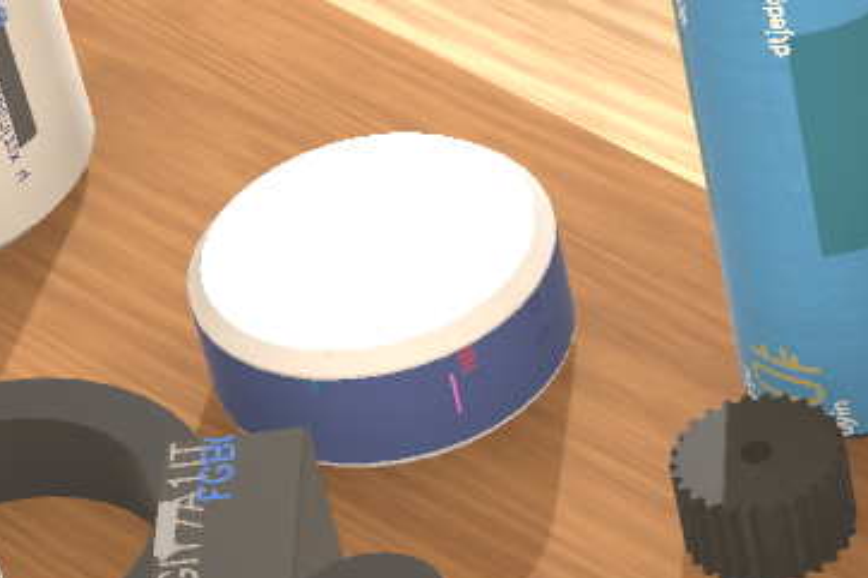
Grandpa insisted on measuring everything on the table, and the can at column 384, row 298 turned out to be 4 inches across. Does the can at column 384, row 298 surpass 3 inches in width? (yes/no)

Yes

